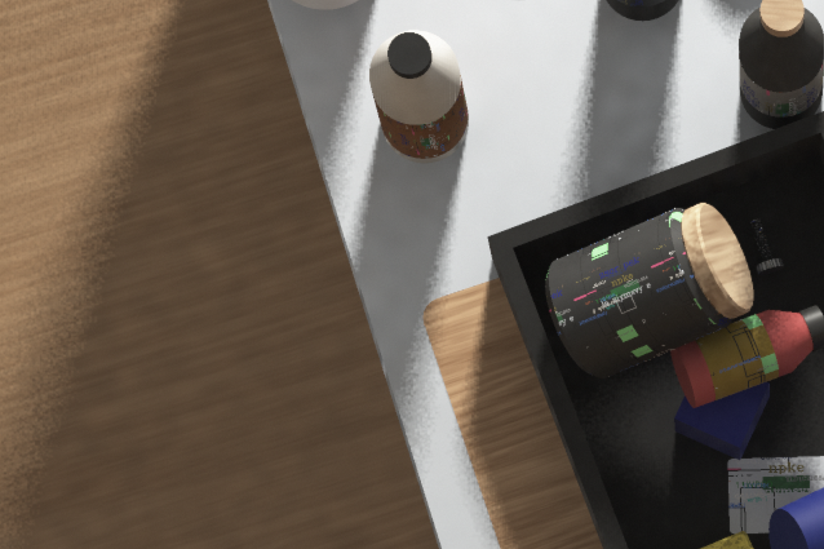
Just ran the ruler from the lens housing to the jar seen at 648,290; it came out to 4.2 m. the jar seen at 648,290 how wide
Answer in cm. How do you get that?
Depth = 420.0 cm (as stated)
Opposite edges: (624, 231), (674, 348)
Size in pixels = √((674 - 624)² + (348 - 231)²) = 127 px
Focal length ≈ 6130 px
Physical size = depth · size in pixels / focal length = 420.0 · 127 / 6130 = 8.7 cm
